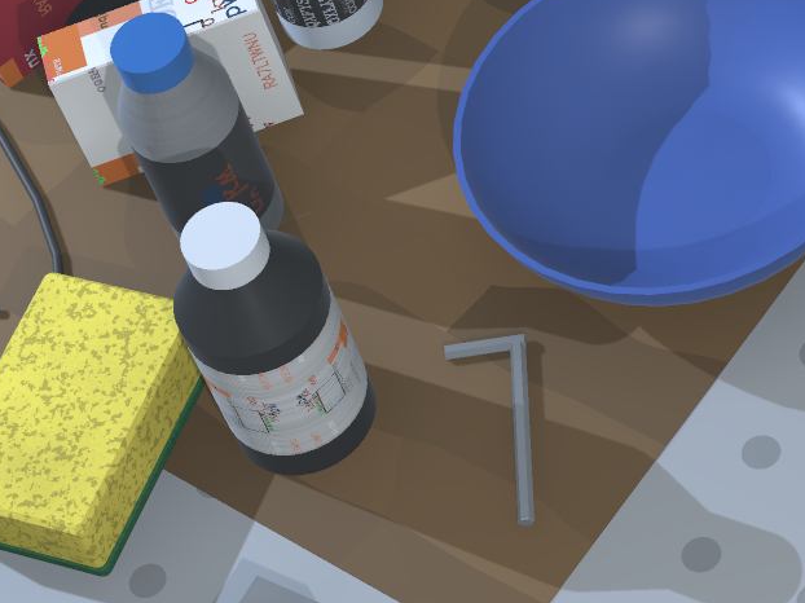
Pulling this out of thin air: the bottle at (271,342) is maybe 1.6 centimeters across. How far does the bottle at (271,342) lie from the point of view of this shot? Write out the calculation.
Real span ≈ 5.5 cm
Opposite edges: (201, 370), (335, 303)
Span in the image = √((335 - 201)² + (370 - 303)²) = 150 px
Focal length ≈ 3170 px
Distance from the camera = focal length × real span / span in the image = 3170 × 5.5 / 150 = 116.2 cm
